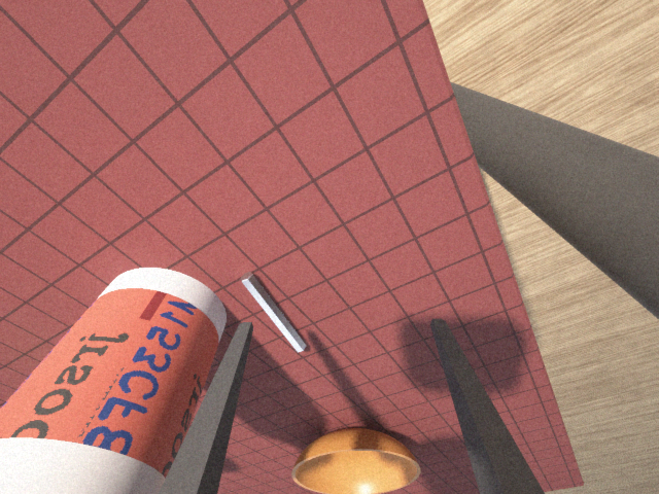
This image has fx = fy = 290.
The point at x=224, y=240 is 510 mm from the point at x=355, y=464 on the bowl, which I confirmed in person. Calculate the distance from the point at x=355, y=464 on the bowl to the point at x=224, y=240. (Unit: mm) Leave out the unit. 510
